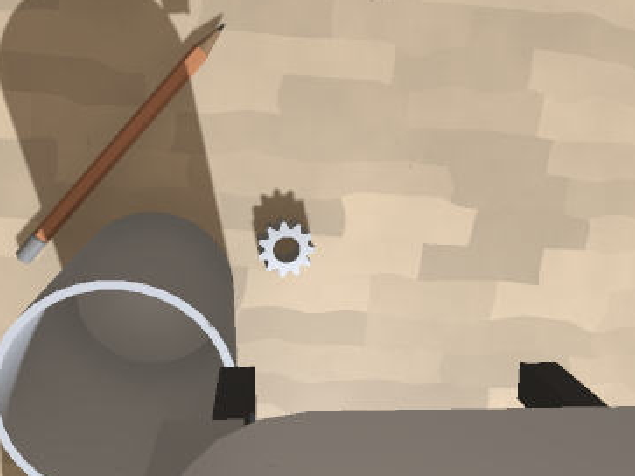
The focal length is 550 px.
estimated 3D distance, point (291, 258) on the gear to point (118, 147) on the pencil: 3.9 in
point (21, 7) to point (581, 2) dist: 10.3 in
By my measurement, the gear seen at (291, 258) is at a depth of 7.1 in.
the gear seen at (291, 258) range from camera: 7.1 in
